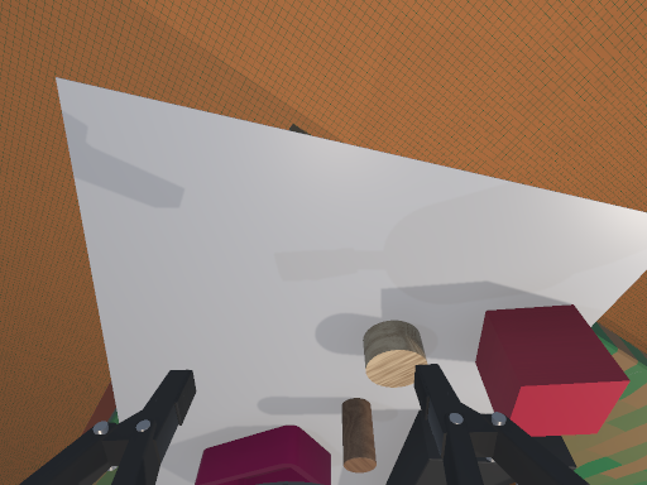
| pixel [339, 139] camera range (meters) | 0.895 |
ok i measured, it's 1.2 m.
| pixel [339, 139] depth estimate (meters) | 1.2 |
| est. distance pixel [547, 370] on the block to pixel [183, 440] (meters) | 0.45 |
